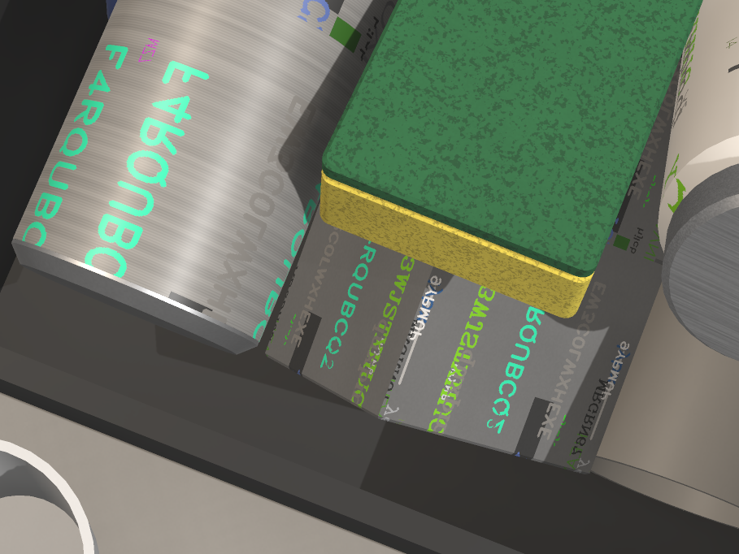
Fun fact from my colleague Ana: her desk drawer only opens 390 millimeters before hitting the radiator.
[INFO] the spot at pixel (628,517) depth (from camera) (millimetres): 537
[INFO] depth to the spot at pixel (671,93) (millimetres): 464
